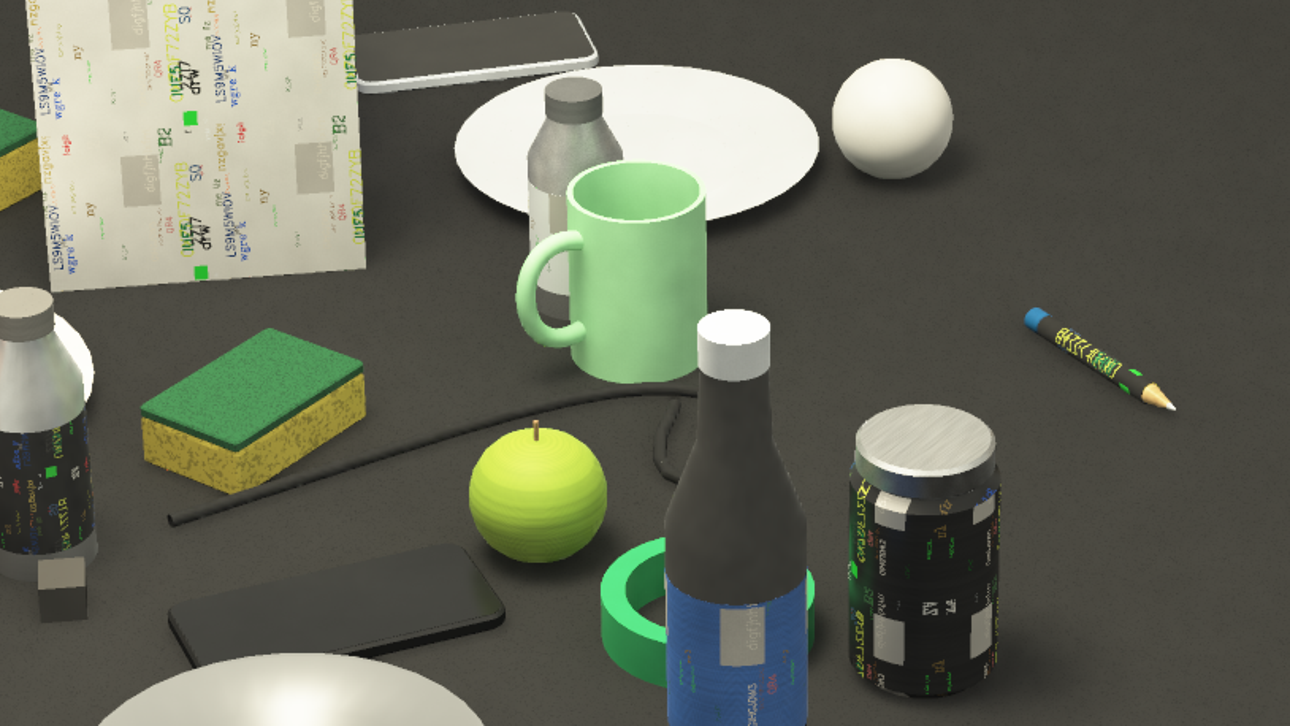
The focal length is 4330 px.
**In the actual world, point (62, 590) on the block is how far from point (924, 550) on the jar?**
0.41 metres

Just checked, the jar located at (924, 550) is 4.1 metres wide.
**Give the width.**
That 4.1 metres doesn't fit this picture. I'd estimate 0.07 metres.

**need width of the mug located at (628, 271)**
0.1 metres

